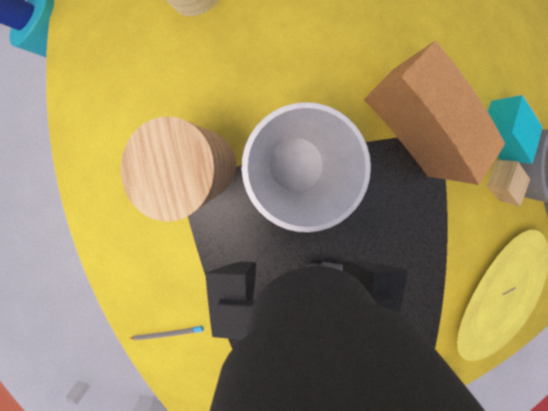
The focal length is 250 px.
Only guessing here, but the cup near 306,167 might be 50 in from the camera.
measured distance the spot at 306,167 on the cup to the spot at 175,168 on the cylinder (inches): 4.5
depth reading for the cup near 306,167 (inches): 8.3
